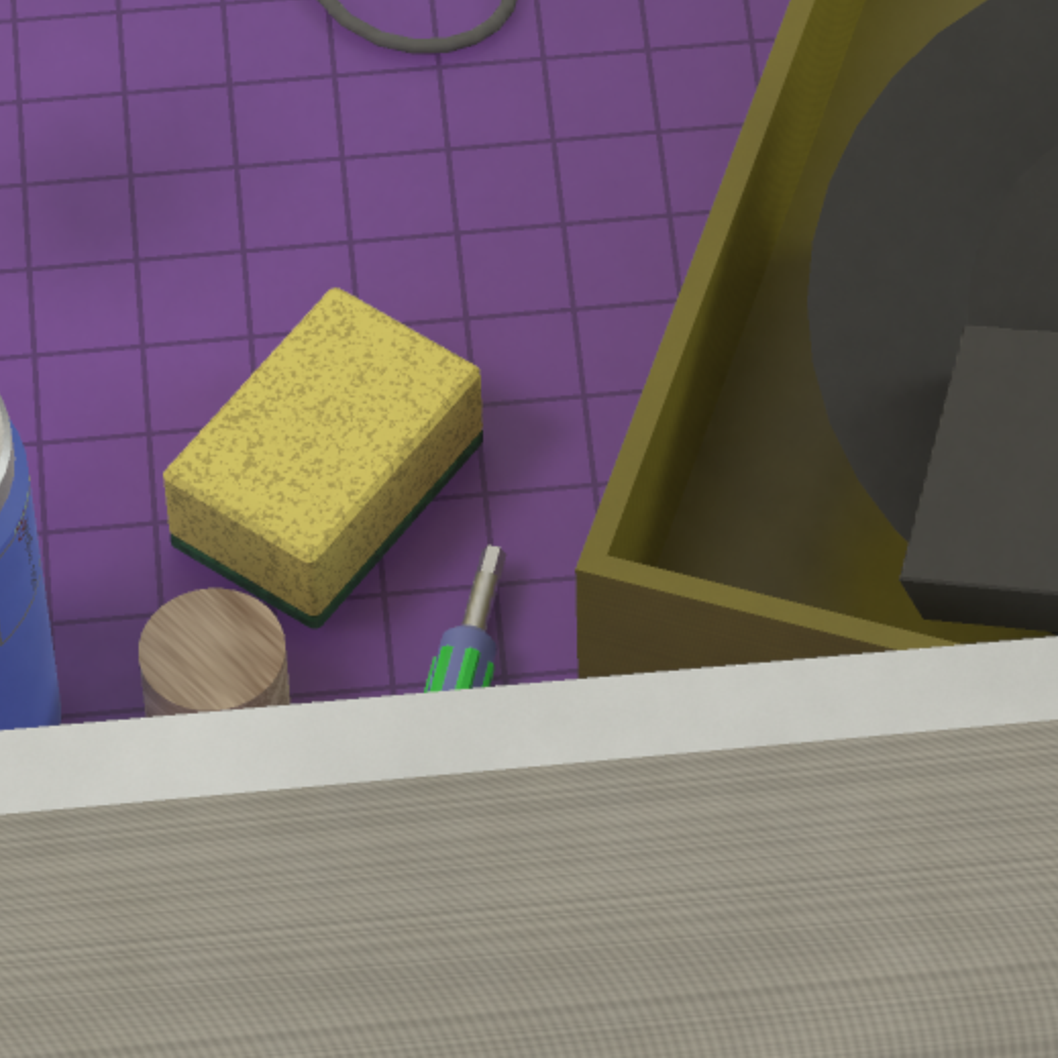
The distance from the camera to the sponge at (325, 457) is 1.95m.
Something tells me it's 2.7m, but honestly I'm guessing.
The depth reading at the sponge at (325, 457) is 1.95m.
